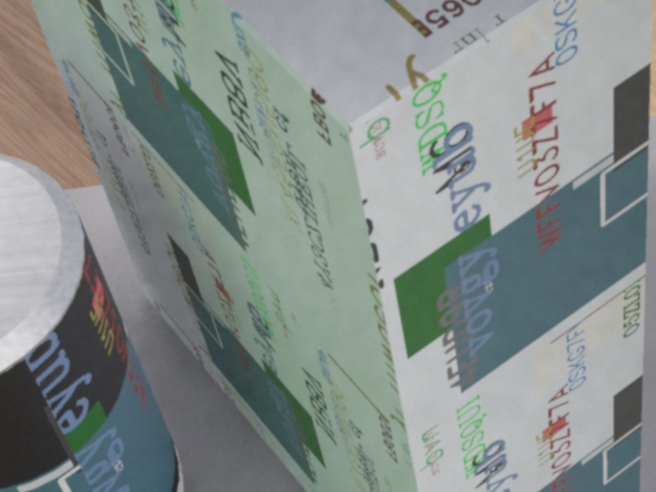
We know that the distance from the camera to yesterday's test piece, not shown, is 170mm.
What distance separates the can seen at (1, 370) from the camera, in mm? approximately 377mm
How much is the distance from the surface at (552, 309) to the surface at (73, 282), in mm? approximately 106mm
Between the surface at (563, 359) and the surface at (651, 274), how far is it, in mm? approximately 146mm
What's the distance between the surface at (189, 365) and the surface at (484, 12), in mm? approximately 250mm
